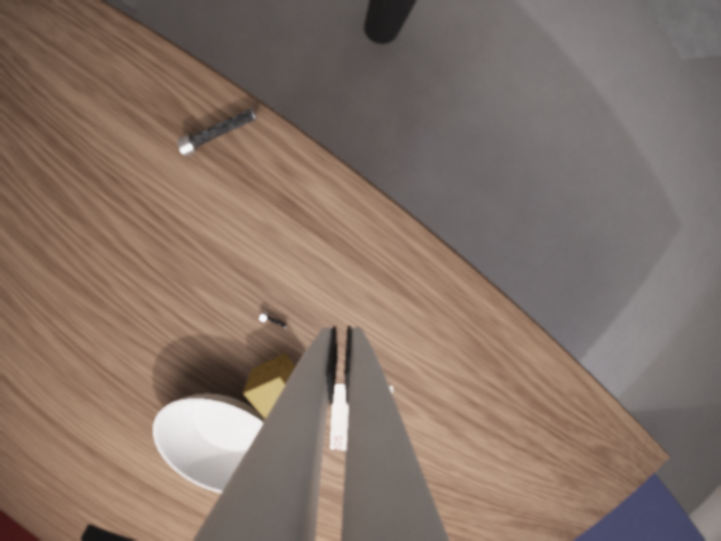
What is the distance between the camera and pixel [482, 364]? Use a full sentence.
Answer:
Relative to the camera, pixel [482, 364] sits at a depth of 32 centimeters.
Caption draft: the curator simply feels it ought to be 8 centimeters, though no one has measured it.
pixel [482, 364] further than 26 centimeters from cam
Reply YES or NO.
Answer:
YES
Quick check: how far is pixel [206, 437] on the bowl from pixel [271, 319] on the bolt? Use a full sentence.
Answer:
The direct distance between pixel [206, 437] on the bowl and pixel [271, 319] on the bolt works out to 16 centimeters.
